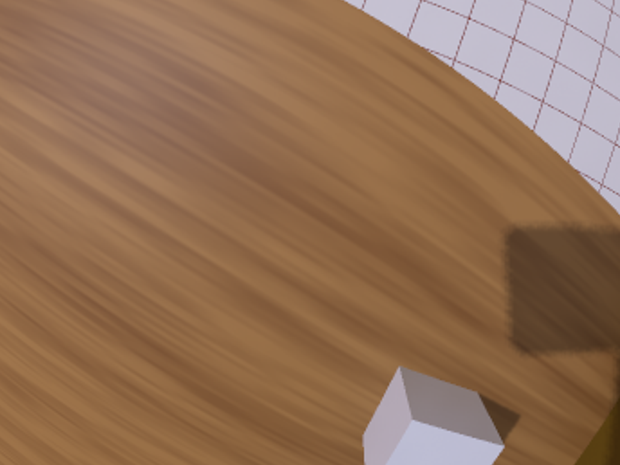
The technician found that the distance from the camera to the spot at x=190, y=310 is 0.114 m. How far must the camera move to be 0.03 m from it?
0.084 m

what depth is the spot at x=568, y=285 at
approximately 0.104 m

